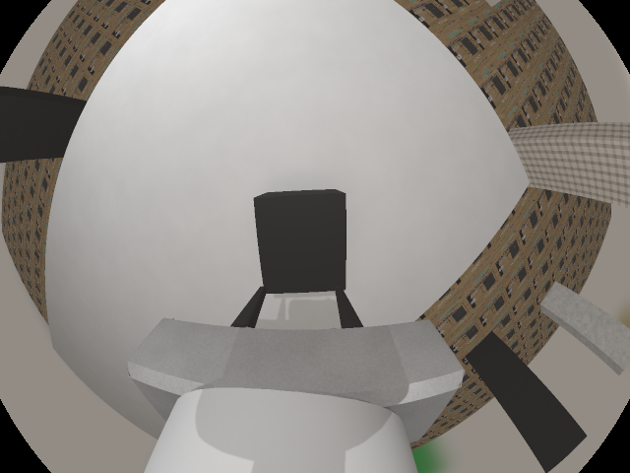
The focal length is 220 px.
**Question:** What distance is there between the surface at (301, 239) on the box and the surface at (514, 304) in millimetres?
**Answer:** 2599 millimetres

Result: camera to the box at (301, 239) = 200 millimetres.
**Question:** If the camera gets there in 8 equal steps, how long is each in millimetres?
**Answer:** 25 millimetres

